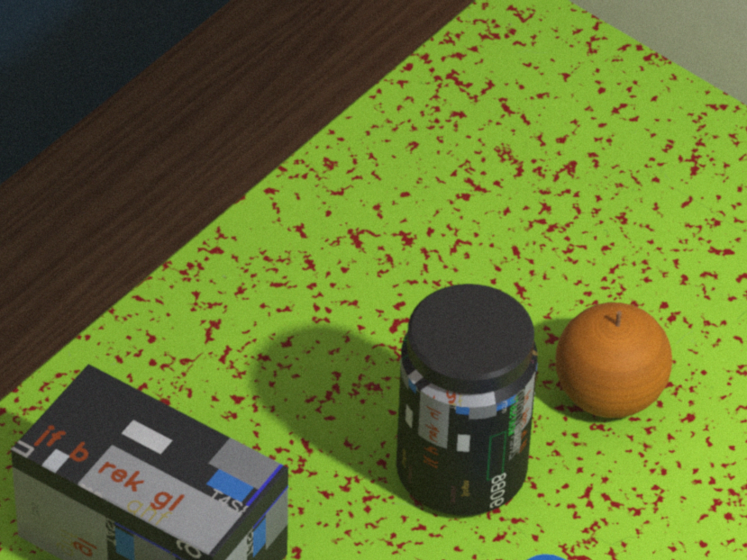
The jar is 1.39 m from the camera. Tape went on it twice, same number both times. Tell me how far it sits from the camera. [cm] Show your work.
Depth = 139.0 cm (given)
Answer: 139.0 cm
